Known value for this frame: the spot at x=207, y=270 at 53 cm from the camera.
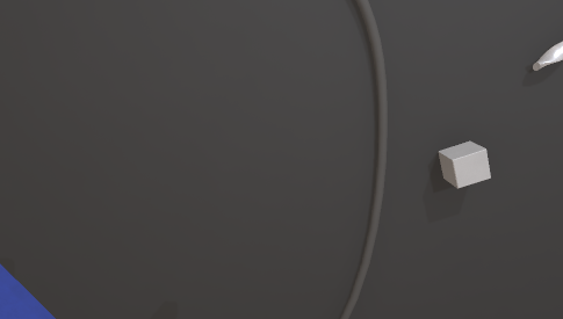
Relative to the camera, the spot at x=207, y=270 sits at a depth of 53 cm.
